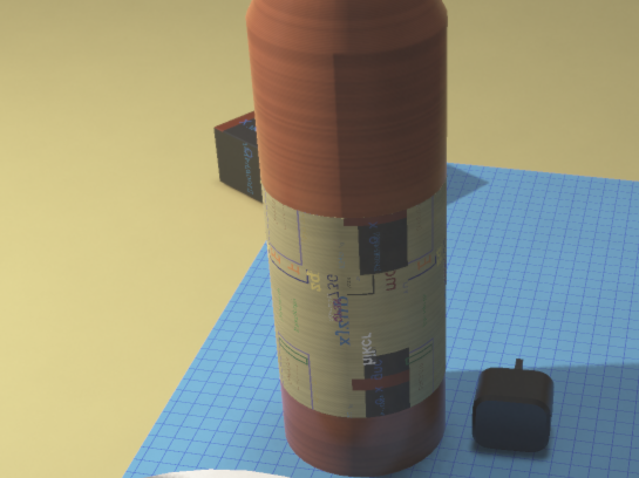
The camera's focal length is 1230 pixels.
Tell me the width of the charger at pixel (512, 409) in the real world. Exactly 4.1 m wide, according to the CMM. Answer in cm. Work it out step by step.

4.1 m can't be right, so I'll go by the picture.
Depth ≈ 64.1 cm
Endpoints: (474, 400), (552, 408)
Size in the image = √((552 - 474)² + (408 - 400)²) = 78 px
Real size = depth × size in the image / focal length = 64.1 × 78 / 1230 = 4.1 cm
